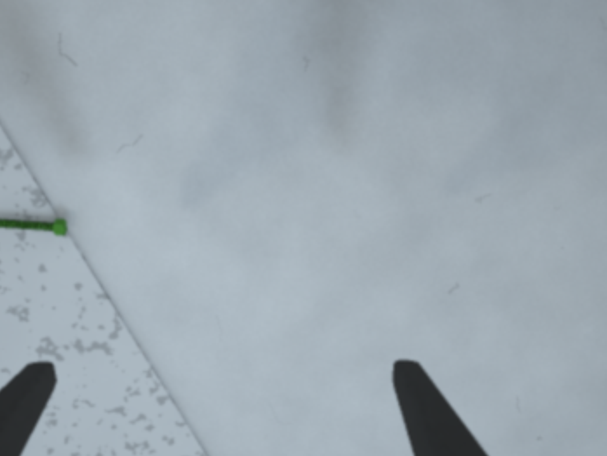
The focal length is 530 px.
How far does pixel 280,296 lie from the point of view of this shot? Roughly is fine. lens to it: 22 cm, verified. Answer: 22 cm
